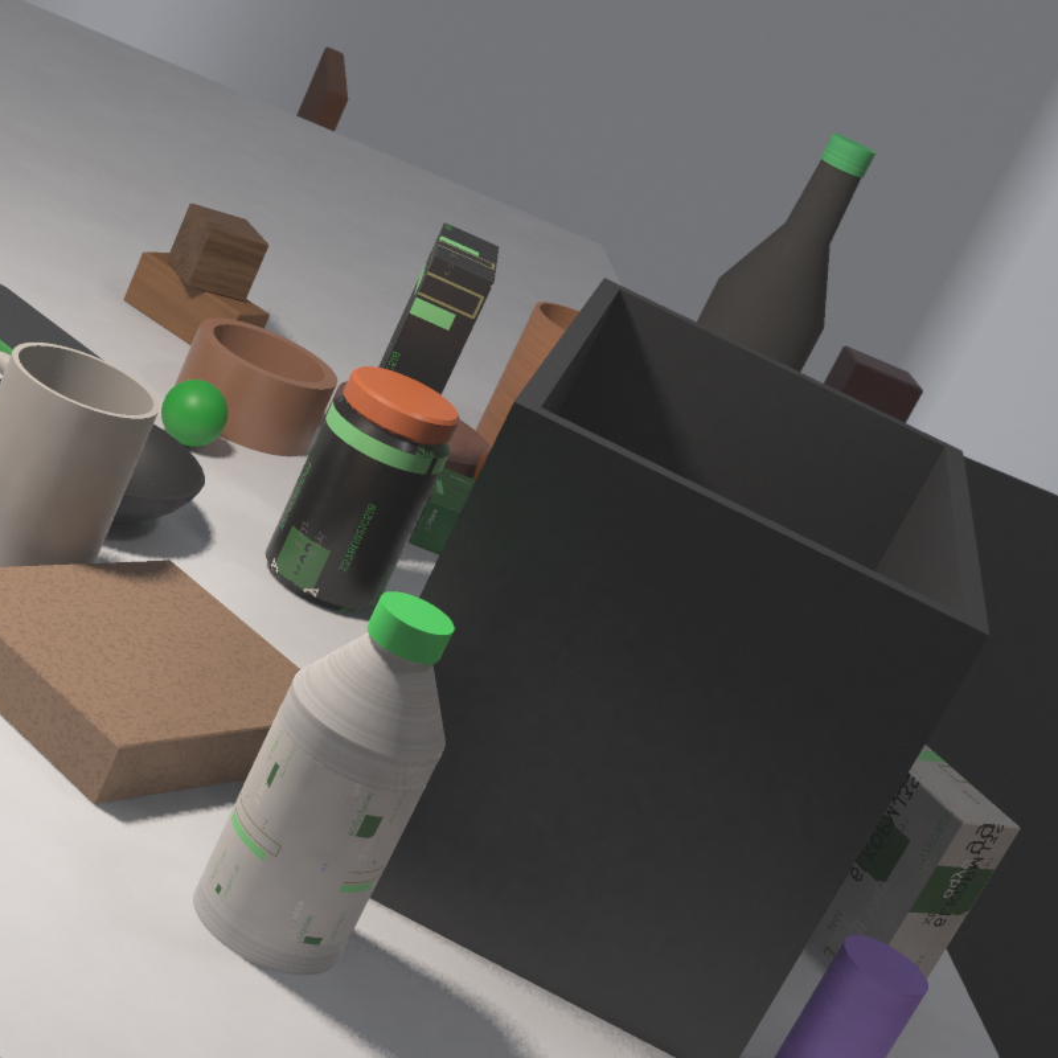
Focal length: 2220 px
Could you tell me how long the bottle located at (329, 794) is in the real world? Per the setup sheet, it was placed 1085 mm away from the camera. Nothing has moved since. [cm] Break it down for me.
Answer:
Depth: about 108.5 cm, as given
Edge pixels: (250, 961), (422, 601)
Apparent span = sqrt((422 - 250)^2 + (961 - 601)^2) = 399 px
Physical span = depth * apparent span / focal length = 108.5 * 399 / 2220 = 19.5 cm
